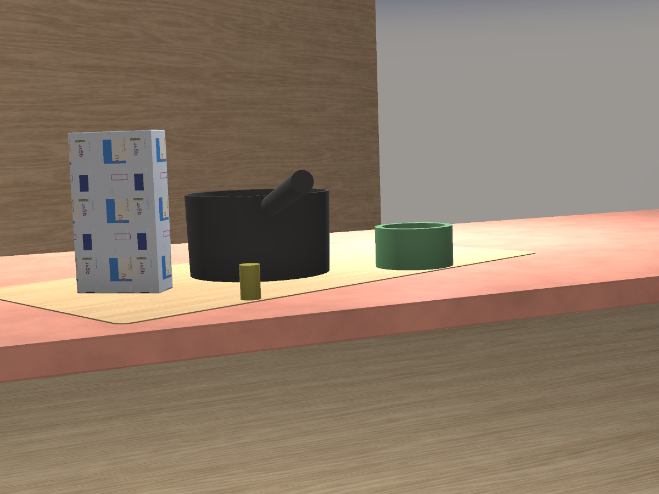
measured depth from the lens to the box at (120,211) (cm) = 100.7
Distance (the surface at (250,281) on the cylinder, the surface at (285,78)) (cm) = 489
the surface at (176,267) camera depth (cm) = 123.1
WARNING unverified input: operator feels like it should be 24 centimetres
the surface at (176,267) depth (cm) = 123.1
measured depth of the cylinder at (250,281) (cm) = 94.1
